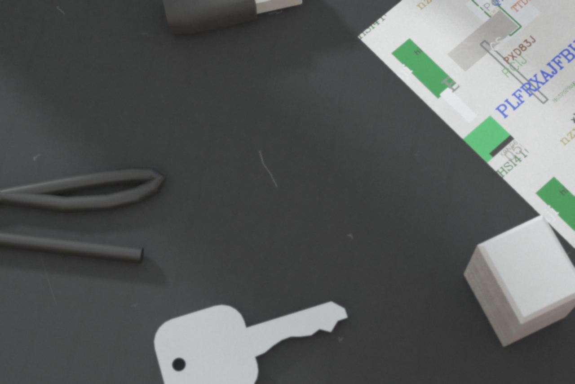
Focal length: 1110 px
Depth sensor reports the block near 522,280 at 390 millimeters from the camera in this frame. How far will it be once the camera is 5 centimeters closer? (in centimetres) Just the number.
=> 34
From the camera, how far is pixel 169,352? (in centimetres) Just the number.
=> 42.1
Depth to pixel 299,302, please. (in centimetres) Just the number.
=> 43.2
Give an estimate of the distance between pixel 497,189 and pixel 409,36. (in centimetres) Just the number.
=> 7.6
